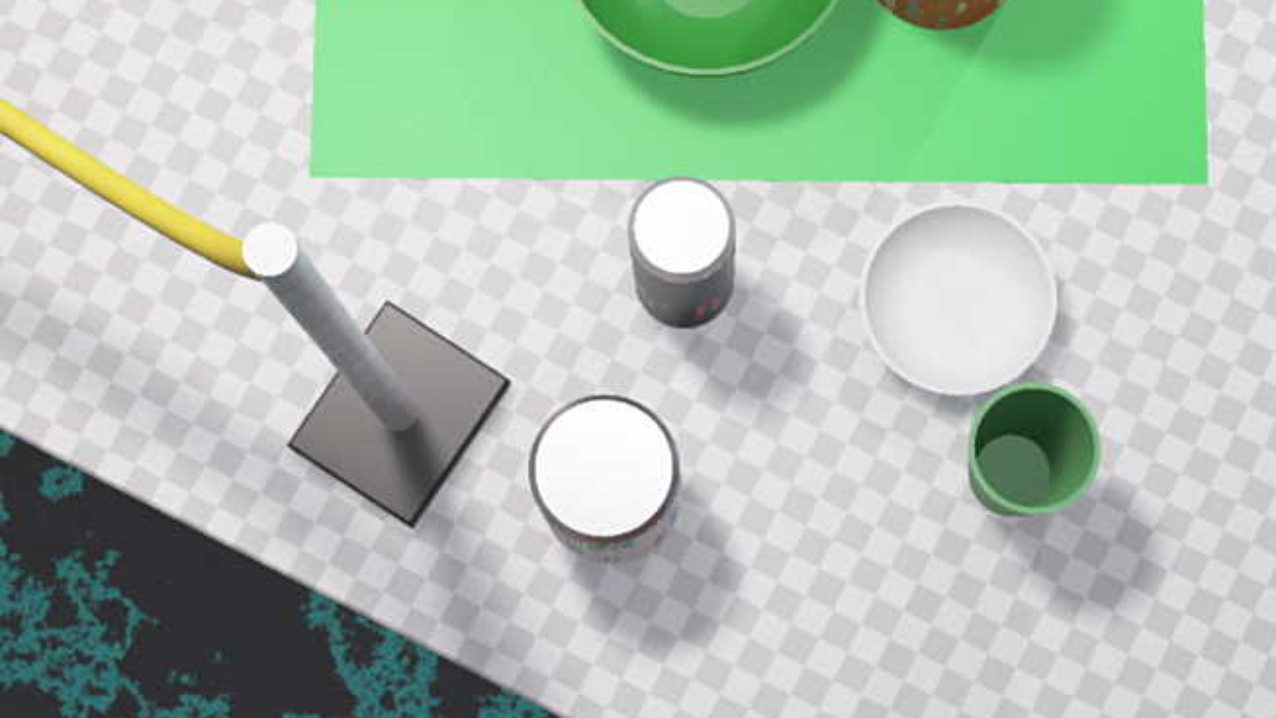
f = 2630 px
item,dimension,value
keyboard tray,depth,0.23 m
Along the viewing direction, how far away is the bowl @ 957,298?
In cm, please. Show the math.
Actual span ≈ 10.3 cm
Edge pixels: (888, 228), (1027, 366)
Apparent span = sqrt((1027 - 888)^2 + (366 - 228)^2) = 196 px
Distance = focal length * actual span / apparent span = 2630 * 10.3 / 196 = 138.2 cm
